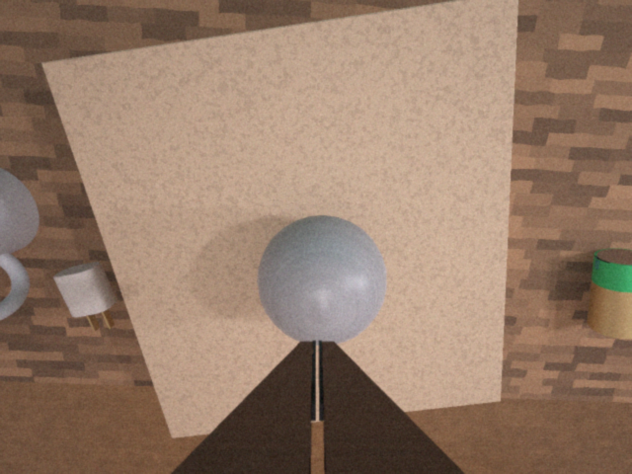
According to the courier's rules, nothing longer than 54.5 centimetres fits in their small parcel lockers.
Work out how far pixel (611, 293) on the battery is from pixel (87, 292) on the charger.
38.7 centimetres
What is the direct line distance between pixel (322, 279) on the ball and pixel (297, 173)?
7.4 centimetres
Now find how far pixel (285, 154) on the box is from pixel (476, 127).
10.6 centimetres
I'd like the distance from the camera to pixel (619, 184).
25.7 centimetres
